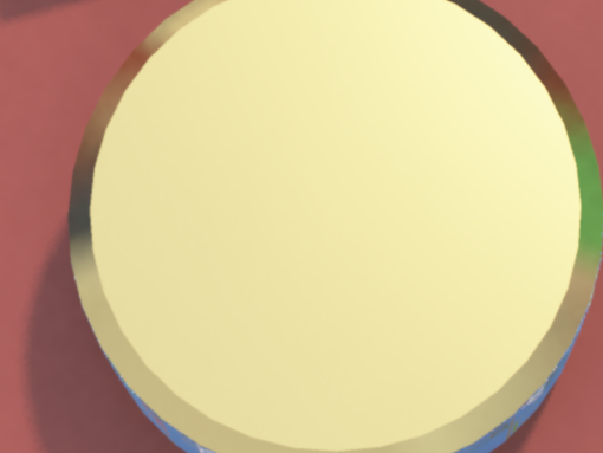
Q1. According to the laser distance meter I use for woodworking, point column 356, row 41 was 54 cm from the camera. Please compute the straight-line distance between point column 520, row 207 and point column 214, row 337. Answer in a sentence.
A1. It comes to 6.9 cm.

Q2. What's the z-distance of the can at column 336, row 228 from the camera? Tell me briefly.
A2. 53.1 cm.

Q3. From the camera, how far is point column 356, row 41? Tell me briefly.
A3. 54 cm.

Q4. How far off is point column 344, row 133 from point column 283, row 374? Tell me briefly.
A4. 5.3 cm

